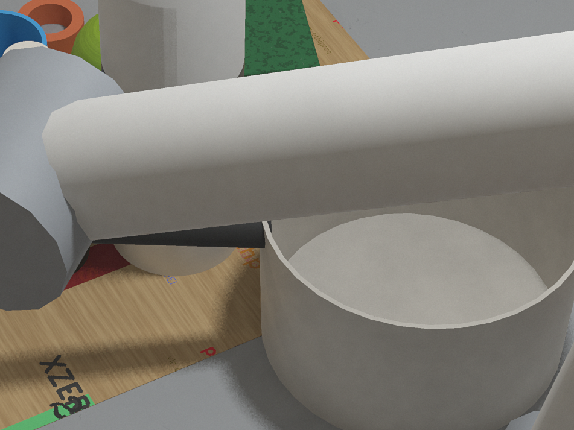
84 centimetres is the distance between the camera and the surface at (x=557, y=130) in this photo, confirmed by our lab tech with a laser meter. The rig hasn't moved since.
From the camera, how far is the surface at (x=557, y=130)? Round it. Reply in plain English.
The camera is 84 centimetres from the surface at (x=557, y=130).
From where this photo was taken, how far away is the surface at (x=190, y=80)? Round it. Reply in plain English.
It's 123 centimetres away.
